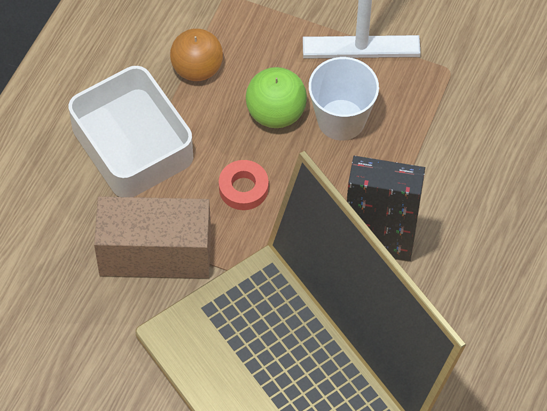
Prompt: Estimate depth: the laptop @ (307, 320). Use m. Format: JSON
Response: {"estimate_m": 2.33}

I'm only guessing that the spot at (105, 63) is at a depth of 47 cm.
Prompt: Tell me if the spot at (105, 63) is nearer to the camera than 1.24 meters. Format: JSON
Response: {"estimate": false}

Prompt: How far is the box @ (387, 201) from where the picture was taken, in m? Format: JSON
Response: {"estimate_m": 2.26}

